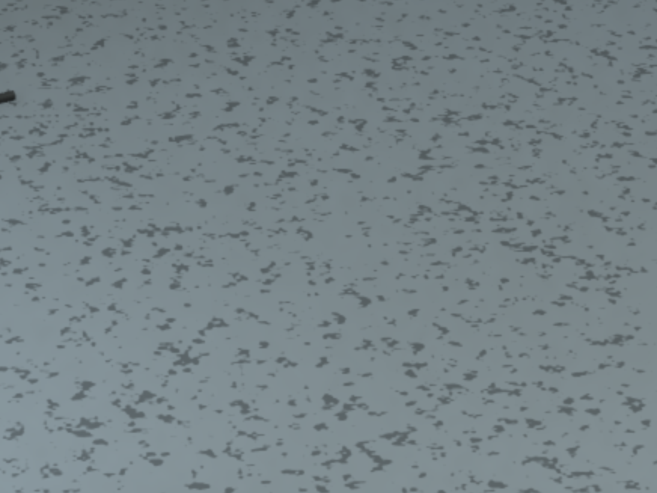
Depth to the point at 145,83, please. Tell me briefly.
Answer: Along the camera's viewing axis, the point at 145,83 is 112.7 centimetres out.
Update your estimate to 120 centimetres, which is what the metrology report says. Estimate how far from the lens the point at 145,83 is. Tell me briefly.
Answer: In camera coordinates, the point at 145,83 has a depth of 120 centimetres.
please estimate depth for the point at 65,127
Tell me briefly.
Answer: The camera is separated from the point at 65,127 by 116.4 centimetres.
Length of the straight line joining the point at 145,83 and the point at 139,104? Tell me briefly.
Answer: The Euclidean distance from the point at 145,83 to the point at 139,104 measures 2 centimetres.
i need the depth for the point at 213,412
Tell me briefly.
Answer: Relative to the camera, the point at 213,412 sits at a depth of 97.3 centimetres.
